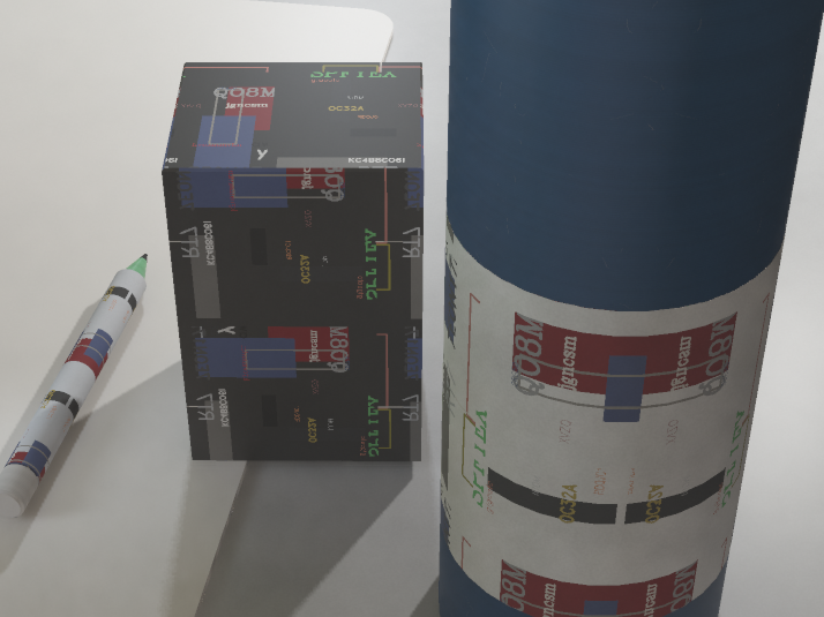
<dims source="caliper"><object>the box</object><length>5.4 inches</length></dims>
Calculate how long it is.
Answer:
5.4 inches.
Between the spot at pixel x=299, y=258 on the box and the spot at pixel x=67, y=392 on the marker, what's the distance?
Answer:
4.6 inches.
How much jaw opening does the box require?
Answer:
3.1 inches.
